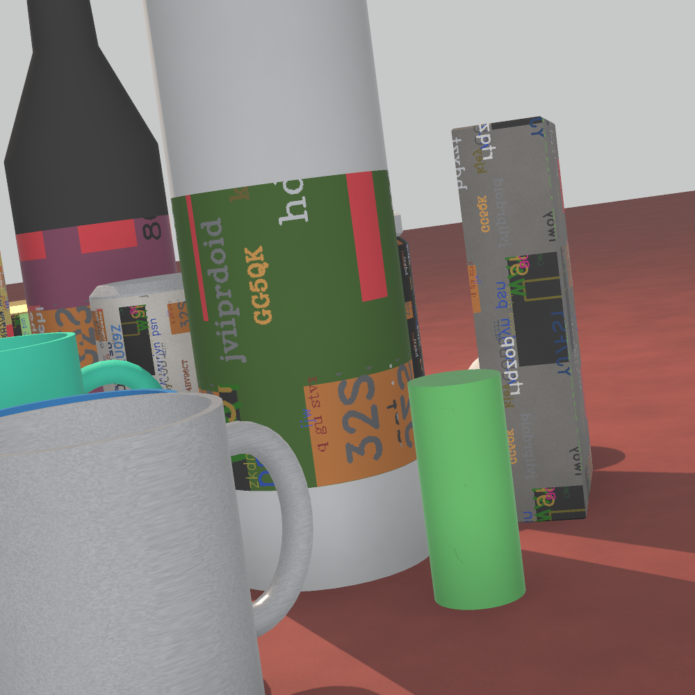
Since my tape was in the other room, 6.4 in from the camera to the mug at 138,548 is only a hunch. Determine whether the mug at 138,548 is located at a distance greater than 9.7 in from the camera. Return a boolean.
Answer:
true
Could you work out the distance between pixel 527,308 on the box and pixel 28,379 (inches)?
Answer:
8 in
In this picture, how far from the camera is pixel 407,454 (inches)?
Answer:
18.9 in
